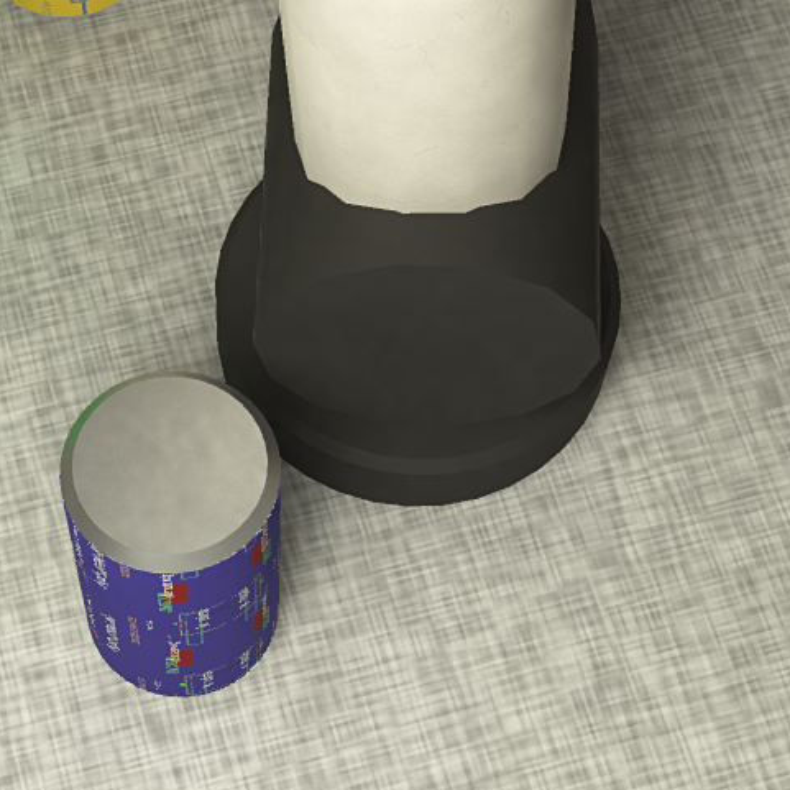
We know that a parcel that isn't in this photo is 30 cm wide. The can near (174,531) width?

In reality, the can near (174,531) is 6.4 cm wide.

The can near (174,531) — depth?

Relative to the camera, the can near (174,531) sits at a depth of 65.3 cm.

